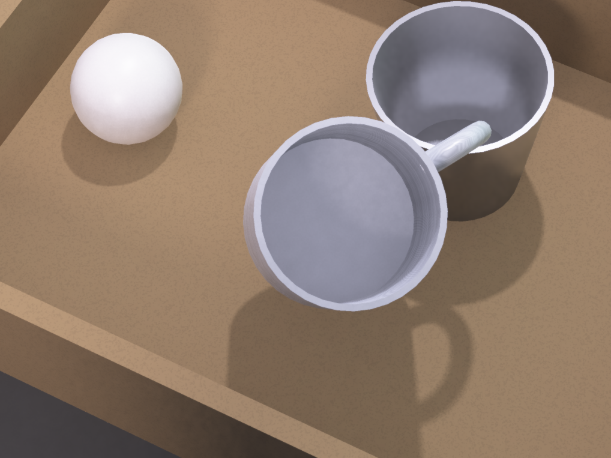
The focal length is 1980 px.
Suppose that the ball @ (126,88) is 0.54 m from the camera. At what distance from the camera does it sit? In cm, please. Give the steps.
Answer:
Distance from the camera ~ 54.0 cm, as given
No estimate is needed, so the answer is 54.0 cm.
